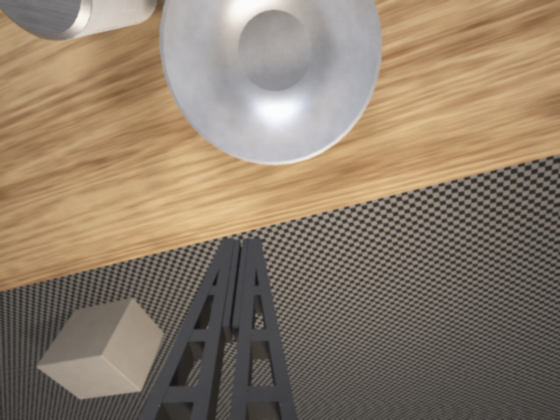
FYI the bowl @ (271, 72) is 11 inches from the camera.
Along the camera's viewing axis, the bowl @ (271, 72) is 11 inches out.
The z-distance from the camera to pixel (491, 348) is 58 inches.
